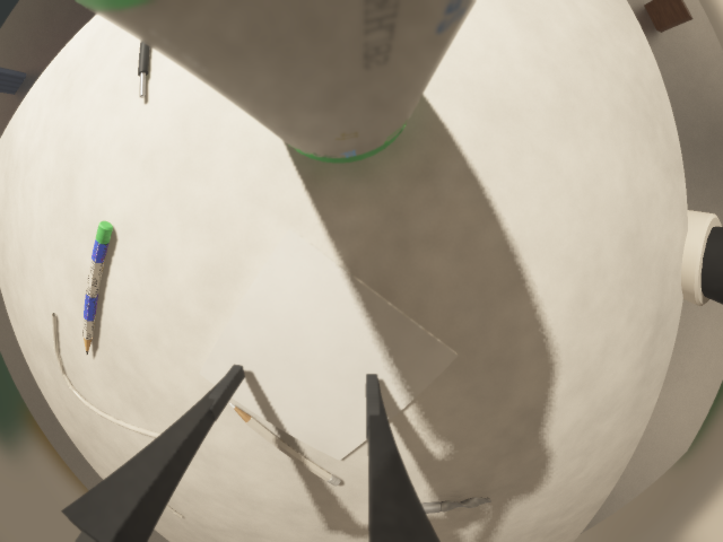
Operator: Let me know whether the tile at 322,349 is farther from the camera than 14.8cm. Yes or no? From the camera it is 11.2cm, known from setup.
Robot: no
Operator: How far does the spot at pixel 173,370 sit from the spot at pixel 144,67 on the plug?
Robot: 15.7cm
